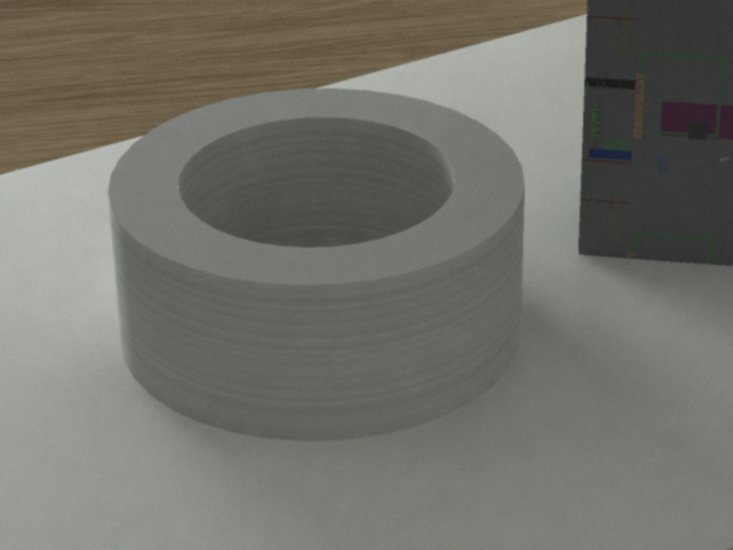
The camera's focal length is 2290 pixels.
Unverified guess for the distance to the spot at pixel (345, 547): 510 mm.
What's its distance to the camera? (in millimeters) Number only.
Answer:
565
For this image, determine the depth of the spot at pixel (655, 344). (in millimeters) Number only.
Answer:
644
